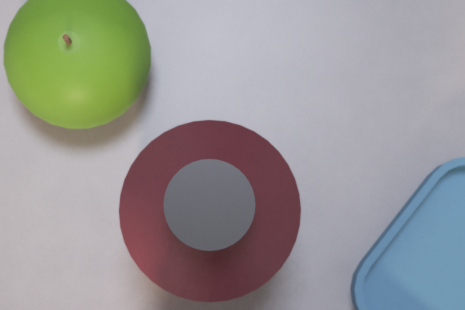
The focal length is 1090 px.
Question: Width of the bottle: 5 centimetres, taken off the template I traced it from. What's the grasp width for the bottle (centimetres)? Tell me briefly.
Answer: 5 centimetres

